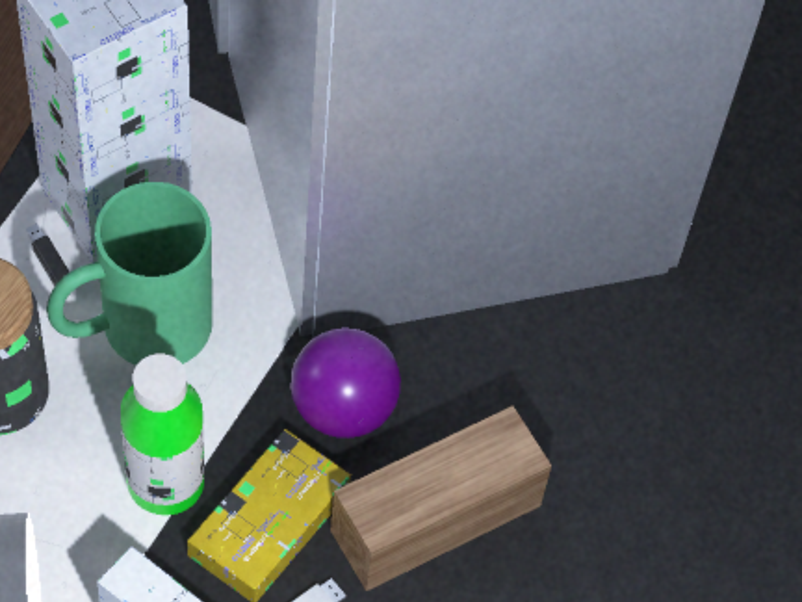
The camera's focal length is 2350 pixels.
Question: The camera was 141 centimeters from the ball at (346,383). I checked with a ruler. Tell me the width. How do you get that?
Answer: Distance ≈ 141.0 cm (as stated)
Opposite edges: (292, 383), (400, 383)
Apparent span = 400 − 292 = 108 px
Real span = distance × apparent span ÷ focal length = 141.0 × 108 ÷ 2350 = 6.5 cm
